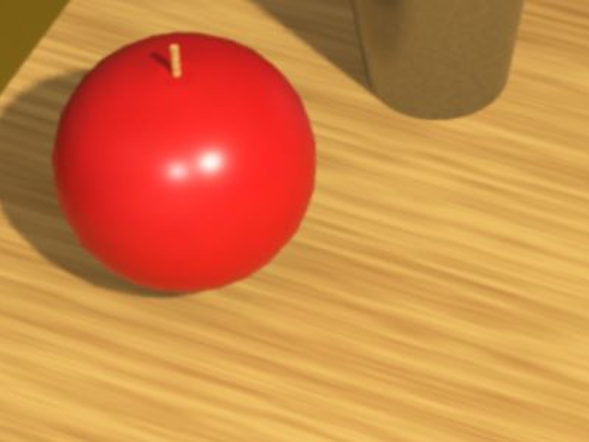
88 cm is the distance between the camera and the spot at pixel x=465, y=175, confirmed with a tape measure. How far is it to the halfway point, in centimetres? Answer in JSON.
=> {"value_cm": 44}
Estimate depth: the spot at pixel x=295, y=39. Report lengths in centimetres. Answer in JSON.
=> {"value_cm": 92.8}
